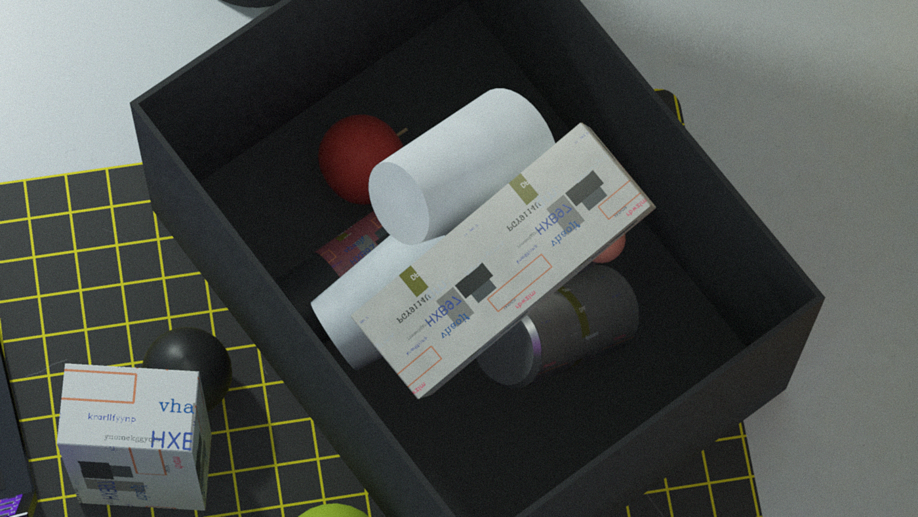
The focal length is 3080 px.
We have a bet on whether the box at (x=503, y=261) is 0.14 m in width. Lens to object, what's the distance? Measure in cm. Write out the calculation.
Real size ≈ 7.6 cm
Edges: (466, 218), (538, 305)
Apparent size = √((538 − 466)² + (305 − 218)²) = 113 px
Distance = focal length × real size ÷ apparent size = 3080 × 7.6 ÷ 113 = 207.2 cm
